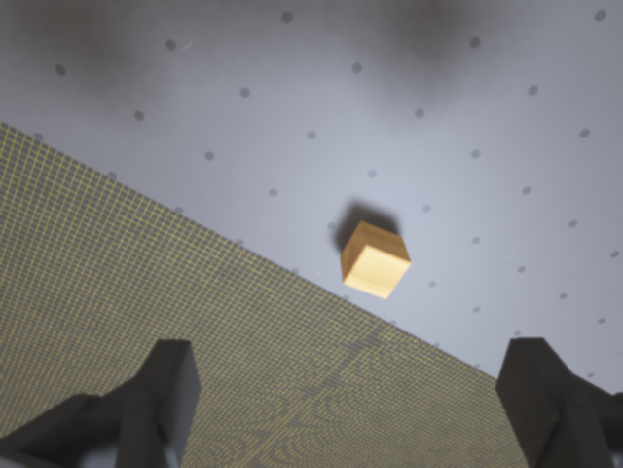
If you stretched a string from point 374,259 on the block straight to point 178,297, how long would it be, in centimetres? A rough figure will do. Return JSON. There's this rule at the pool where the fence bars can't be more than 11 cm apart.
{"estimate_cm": 92}

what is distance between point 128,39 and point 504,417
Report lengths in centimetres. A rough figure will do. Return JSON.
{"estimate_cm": 145}

